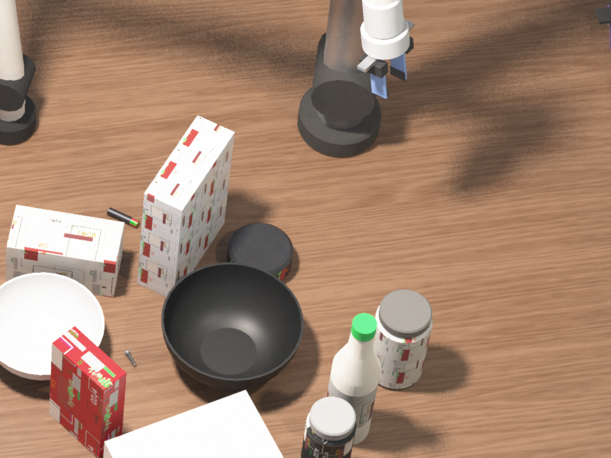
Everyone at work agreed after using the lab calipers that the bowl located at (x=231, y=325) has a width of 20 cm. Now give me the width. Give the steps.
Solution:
Physical span = 20.0 cm, as given
There's nothing to calculate: the width is 20.0 cm.
